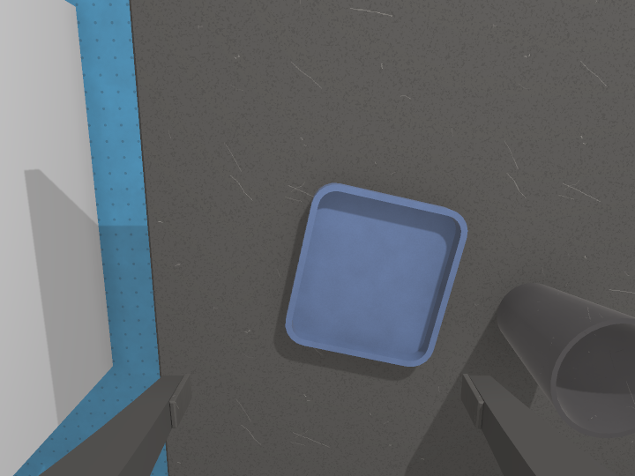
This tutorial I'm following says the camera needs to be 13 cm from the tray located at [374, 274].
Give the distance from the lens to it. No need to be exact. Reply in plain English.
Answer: Relative to the camera, the tray located at [374, 274] sits at a depth of 33 cm.
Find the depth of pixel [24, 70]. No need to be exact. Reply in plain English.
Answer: Relative to the camera, pixel [24, 70] sits at a depth of 73 cm.
